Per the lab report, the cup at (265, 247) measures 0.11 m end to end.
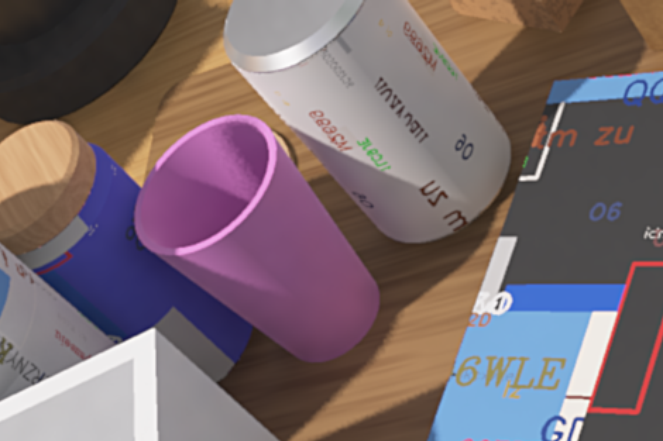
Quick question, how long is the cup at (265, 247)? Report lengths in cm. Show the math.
Real size = 11.0 cm (as stated)
So the length is 11.0 cm.
